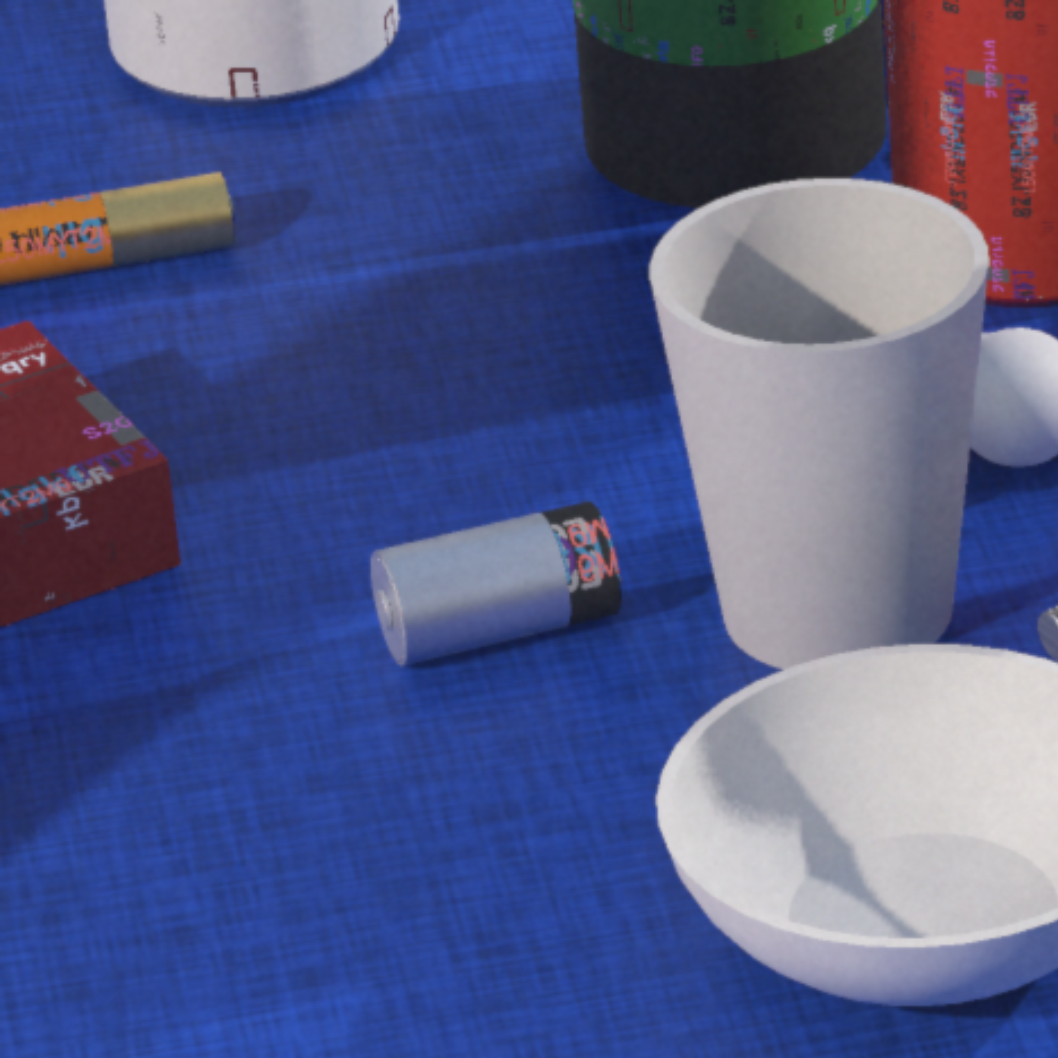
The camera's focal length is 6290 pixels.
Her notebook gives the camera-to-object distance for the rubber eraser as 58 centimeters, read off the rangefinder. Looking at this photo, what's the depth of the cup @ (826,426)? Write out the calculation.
Actual size: about 10.3 cm
Endpoints: (804, 178), (884, 644)
Size in the image = sqrt((884 - 804)^2 + (644 - 178)^2) = 473 px
Depth = focal length * actual size / size in the image = 6290 * 10.3 / 473 = 137.0 cm
